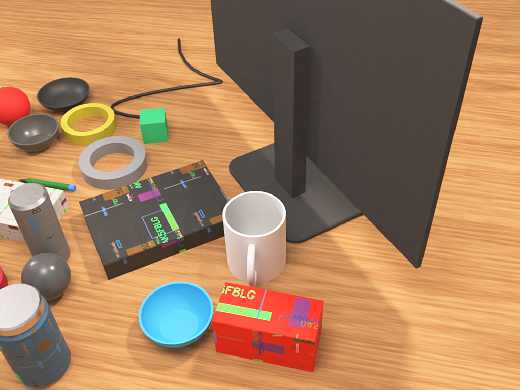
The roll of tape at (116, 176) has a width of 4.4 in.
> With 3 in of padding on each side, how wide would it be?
10.4 in
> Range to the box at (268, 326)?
28.9 in
